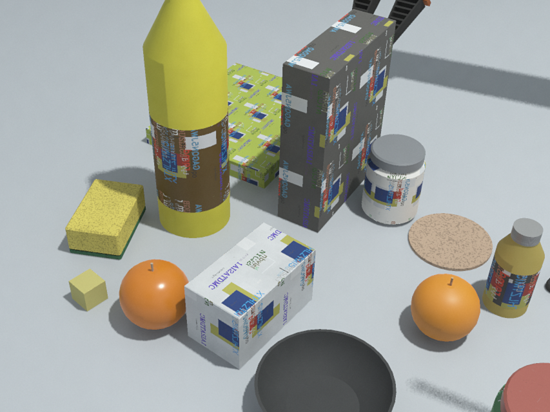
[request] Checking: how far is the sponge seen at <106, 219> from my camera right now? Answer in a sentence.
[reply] The sponge seen at <106, 219> sits 85.8 cm from the camera.
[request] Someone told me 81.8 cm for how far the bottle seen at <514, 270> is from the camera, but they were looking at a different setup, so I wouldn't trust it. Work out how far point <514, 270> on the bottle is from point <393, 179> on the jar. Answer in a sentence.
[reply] In the real scene, point <514, 270> on the bottle and point <393, 179> on the jar are separated by 18.2 cm, point to point.
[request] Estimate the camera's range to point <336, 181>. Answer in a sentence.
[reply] The range from the camera to point <336, 181> is 90.1 cm.
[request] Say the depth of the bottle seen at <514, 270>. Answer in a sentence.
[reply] The z-distance from the camera to the bottle seen at <514, 270> is 76.3 cm.
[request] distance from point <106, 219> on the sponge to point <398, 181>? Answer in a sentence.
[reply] A straight line from point <106, 219> on the sponge to point <398, 181> would be 34.4 cm long.
